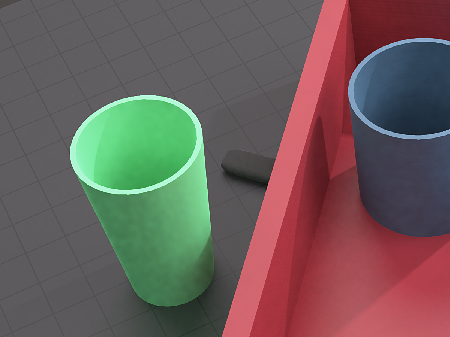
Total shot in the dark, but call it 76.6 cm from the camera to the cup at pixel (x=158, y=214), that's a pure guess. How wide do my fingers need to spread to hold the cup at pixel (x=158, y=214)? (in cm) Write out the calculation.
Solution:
Distance ≈ 77.4 cm
Edge pixels: (102, 226), (206, 174)
Apparent size = √((206 − 102)² + (226 − 174)²) = 116 px
Focal length ≈ 1420 px
Real size = distance × apparent size / focal length = 77.4 × 116 / 1420 = 6.3 cm
